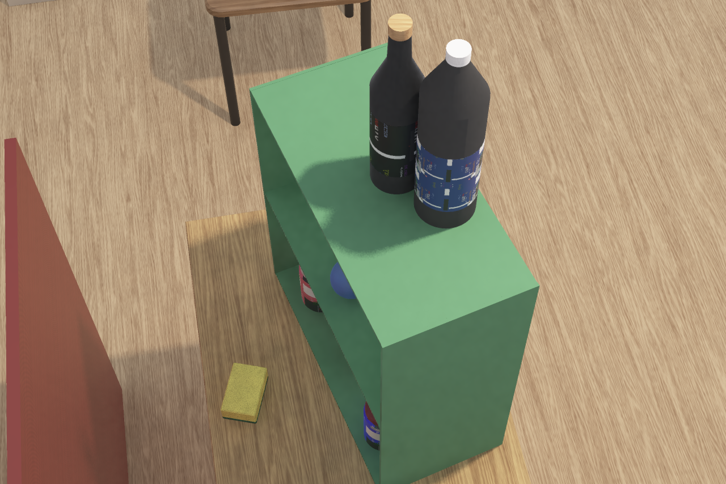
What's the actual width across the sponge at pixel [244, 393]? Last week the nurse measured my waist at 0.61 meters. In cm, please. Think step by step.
Distance ≈ 195.2 cm
Opposite edges: (226, 388), (262, 397)
Span in pixels = sqrt((262 - 226)^2 + (397 - 388)^2) = 37 px
Focal length ≈ 1120 px
Real span = distance * span in pixels / focal length = 195.2 * 37 / 1120 = 6.4 cm
